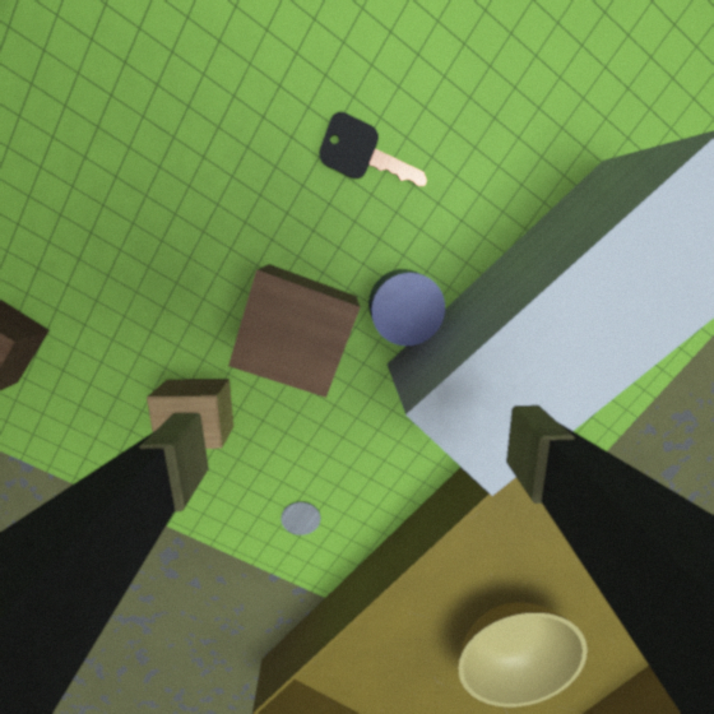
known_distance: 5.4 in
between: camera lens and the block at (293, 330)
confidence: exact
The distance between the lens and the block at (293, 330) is 5.4 in.
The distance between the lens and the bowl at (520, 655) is 8.6 in.
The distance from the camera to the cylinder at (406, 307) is 5.8 in.
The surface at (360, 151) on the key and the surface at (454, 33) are 1.9 in apart.
